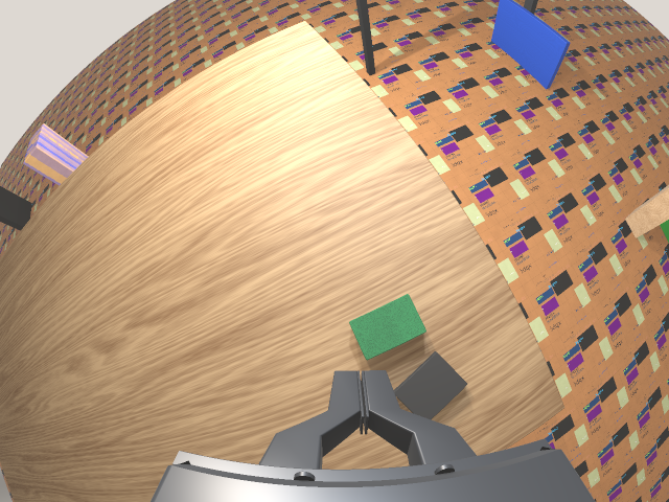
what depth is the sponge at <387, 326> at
~395 millimeters
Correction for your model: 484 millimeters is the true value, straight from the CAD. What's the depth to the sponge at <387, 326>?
484 millimeters
